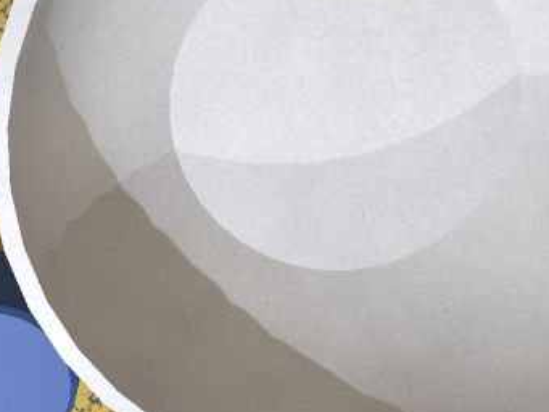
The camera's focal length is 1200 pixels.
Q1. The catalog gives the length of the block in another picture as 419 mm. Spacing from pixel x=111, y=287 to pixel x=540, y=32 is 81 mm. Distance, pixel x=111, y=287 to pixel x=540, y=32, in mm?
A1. 81 mm

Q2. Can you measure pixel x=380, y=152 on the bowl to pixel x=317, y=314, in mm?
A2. 30 mm

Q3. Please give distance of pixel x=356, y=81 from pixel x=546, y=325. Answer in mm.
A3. 51 mm

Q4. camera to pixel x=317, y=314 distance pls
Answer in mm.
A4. 212 mm

